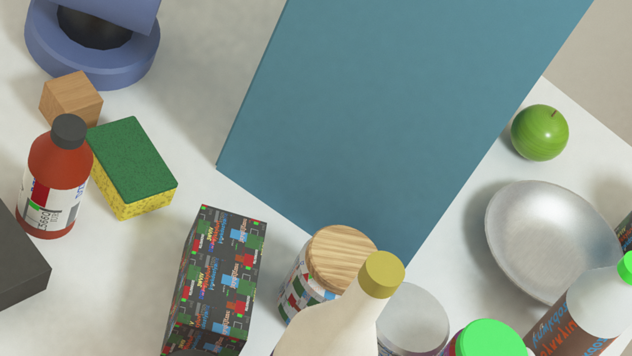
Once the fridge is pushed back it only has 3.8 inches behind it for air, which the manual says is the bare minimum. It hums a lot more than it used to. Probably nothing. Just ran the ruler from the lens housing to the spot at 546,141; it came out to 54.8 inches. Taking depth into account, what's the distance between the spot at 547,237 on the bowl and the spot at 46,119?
21.7 inches
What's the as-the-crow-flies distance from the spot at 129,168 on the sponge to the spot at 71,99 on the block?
3.6 inches
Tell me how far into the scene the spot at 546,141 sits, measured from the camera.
54.8 inches
